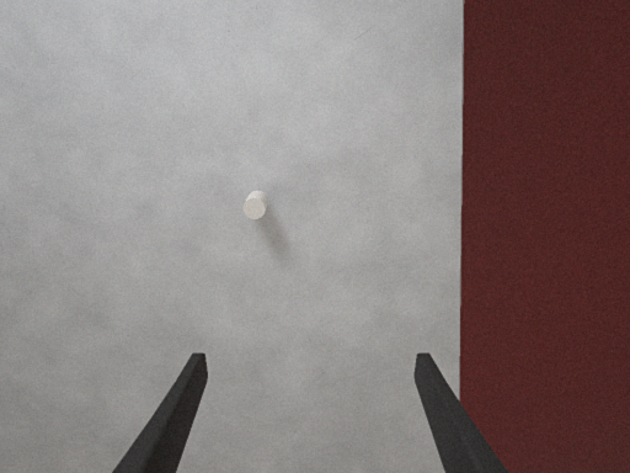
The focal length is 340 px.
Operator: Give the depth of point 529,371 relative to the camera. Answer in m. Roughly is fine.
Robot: 1.21 m
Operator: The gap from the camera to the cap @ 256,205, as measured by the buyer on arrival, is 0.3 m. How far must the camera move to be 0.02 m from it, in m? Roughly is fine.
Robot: 0.28 m
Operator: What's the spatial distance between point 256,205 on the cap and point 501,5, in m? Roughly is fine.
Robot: 0.87 m
